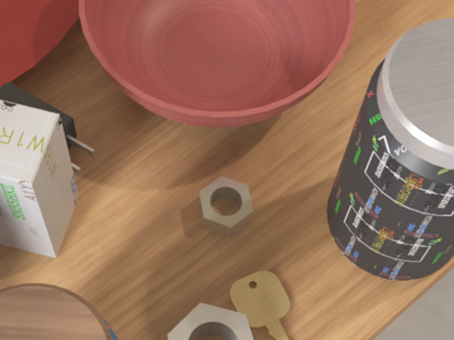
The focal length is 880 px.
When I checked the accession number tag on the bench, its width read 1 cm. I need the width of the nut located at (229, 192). 2.7 cm
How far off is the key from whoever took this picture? 43.7 cm
